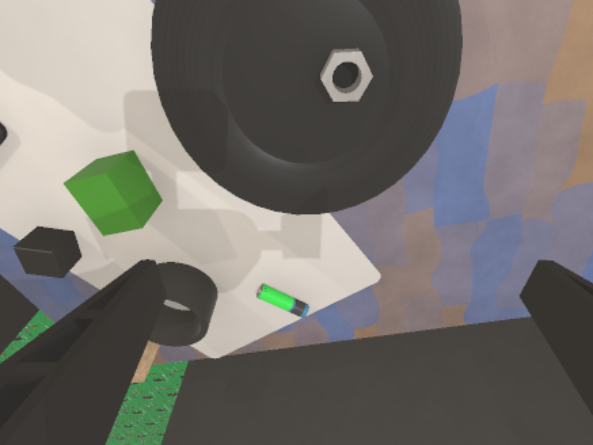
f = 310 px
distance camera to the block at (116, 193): 10.1 inches
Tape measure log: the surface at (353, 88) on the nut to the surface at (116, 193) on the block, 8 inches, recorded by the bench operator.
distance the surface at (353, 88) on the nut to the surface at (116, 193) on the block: 8 inches
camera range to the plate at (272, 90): 9.8 inches
